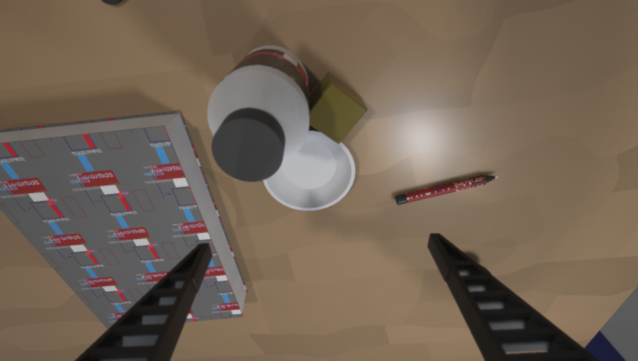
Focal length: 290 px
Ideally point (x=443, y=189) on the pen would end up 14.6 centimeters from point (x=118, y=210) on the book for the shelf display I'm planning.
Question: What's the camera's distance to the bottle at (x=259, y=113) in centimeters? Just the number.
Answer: 12.1

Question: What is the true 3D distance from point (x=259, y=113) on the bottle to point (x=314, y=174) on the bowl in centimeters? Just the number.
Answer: 13.7

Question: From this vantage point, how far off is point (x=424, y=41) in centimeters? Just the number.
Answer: 20.2

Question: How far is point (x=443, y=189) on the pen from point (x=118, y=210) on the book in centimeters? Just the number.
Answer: 27.7

